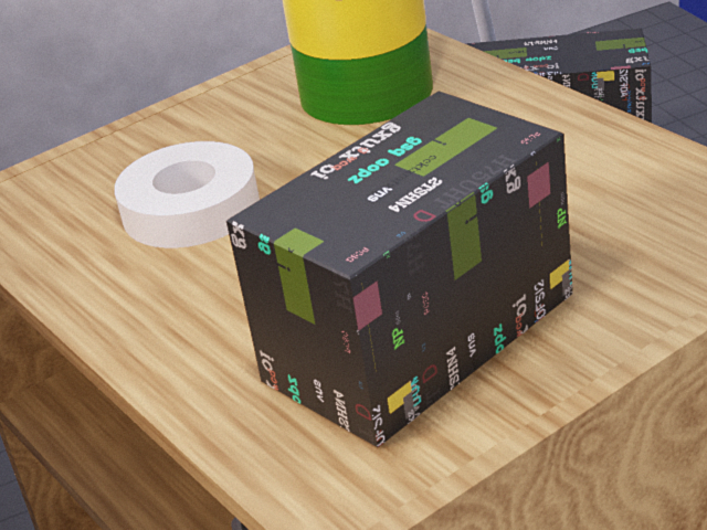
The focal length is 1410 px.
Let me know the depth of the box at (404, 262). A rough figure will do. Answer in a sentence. It's about 52 cm away.
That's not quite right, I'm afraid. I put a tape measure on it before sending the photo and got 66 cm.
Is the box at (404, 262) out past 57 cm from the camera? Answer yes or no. yes
